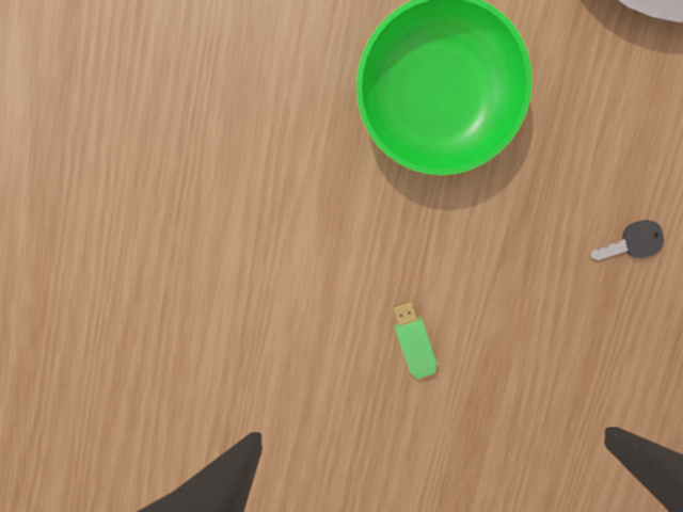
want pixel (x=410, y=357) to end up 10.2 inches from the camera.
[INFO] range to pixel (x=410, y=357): 11.1 inches
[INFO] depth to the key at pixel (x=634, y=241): 10.7 inches
